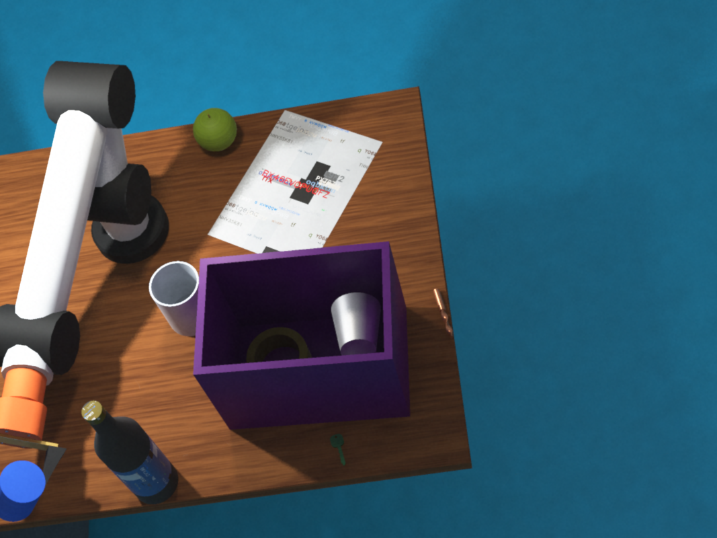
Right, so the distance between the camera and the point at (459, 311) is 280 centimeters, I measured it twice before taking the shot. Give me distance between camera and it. 280 centimeters.
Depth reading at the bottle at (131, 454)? 177 centimeters.
